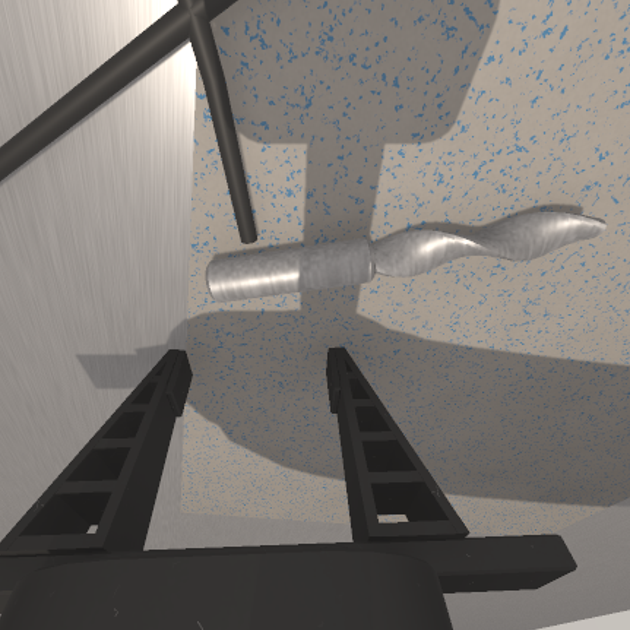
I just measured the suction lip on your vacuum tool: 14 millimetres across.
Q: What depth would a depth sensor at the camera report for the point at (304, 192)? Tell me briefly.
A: The distance from the camera to the point at (304, 192) is 78 millimetres.
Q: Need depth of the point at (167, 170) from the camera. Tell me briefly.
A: Measured from the camera, the point at (167, 170) is 74 millimetres away.
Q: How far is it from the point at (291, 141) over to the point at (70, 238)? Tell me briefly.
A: A string stretched from the point at (291, 141) to the point at (70, 238) would measure 61 millimetres.
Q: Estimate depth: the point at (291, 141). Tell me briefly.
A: The point at (291, 141) is at a depth of 71 millimetres.
